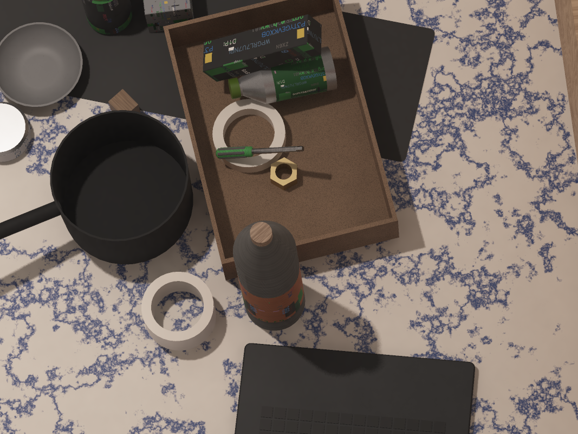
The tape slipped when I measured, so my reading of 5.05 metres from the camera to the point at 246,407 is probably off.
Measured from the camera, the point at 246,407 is 4.4 metres away.
